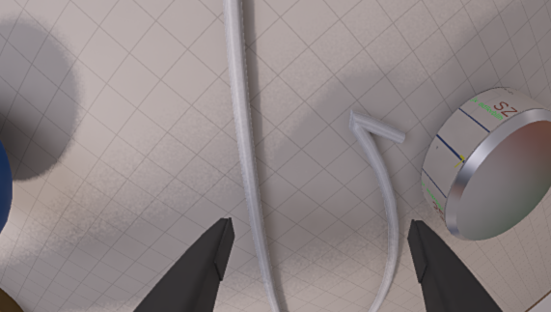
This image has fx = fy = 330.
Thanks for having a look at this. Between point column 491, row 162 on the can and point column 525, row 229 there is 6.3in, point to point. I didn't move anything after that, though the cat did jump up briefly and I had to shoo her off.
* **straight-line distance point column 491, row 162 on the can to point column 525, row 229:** 6.3in
